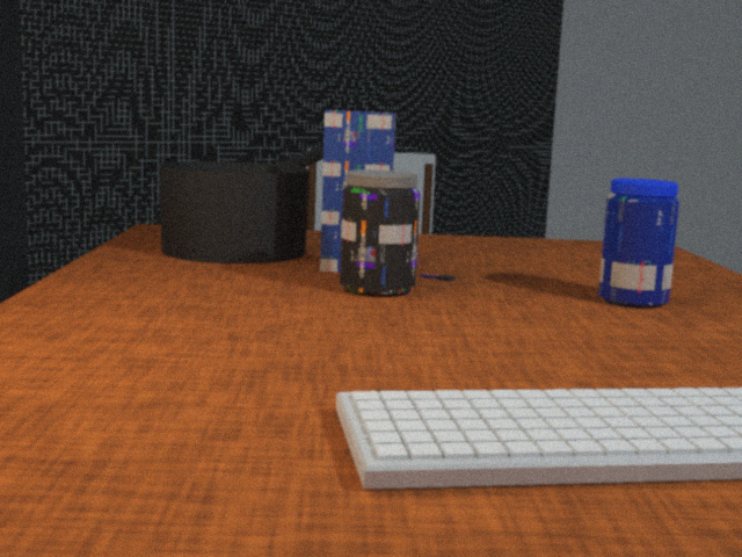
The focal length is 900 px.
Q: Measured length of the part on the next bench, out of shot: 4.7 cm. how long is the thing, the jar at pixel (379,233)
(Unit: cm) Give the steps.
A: Depth ≈ 96.3 cm
Edges: (376, 297), (382, 170)
Size in pixels = √((382 - 376)² + (297 - 170)²) = 127 px
Real size = depth · size in pixels / focal length = 96.3 · 127 / 900 = 13.6 cm
